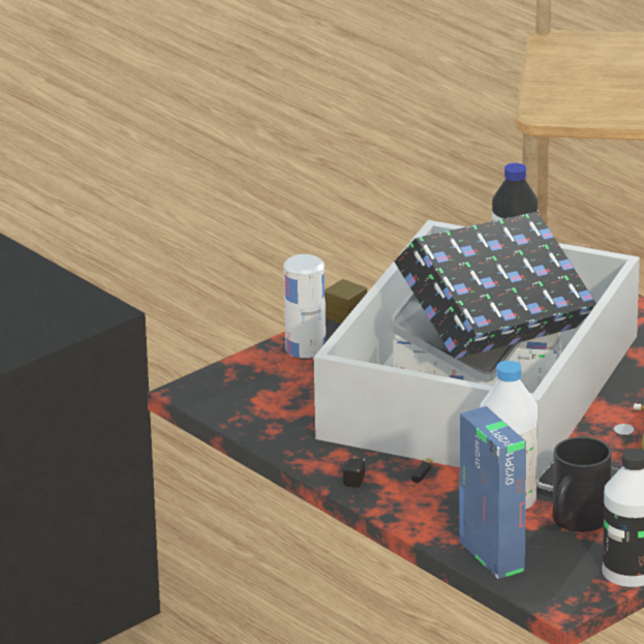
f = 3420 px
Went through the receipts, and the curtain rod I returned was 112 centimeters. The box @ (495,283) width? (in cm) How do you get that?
Depth: about 437.4 cm
Opposite edges: (480, 224), (510, 343)
Size in pixels = sqrt((510 - 480)^2 + (343 - 224)^2) = 123 px
Actual size = depth * size in pixels / focal length = 437.4 * 123 / 3420 = 15.7 cm
